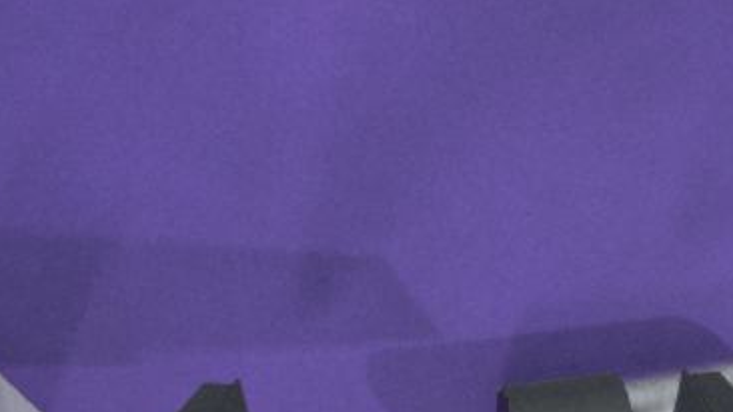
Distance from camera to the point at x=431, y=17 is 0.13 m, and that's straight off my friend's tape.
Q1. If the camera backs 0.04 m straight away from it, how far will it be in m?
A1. 0.17

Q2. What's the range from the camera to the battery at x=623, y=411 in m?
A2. 0.1

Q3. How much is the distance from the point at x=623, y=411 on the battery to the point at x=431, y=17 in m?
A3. 0.09

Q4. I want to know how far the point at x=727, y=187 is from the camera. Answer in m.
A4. 0.12

